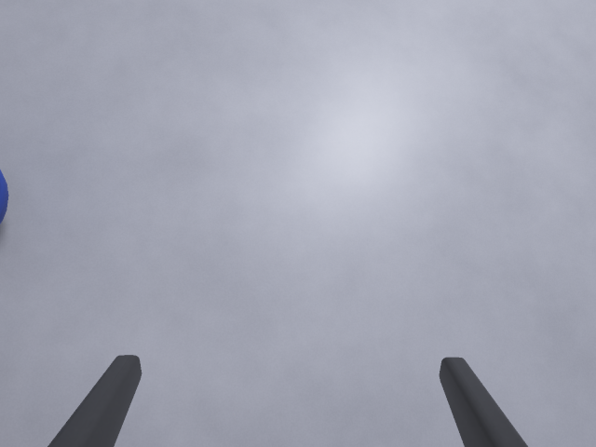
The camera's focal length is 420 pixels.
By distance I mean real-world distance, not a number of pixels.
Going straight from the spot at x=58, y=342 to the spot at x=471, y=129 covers 27.2 centimeters.
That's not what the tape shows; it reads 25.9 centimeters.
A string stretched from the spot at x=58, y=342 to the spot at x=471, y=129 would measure 25.9 centimeters.
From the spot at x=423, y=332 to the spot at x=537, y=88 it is 18.7 centimeters.
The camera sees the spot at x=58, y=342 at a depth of 19.7 centimeters.
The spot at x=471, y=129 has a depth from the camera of 26.7 centimeters.
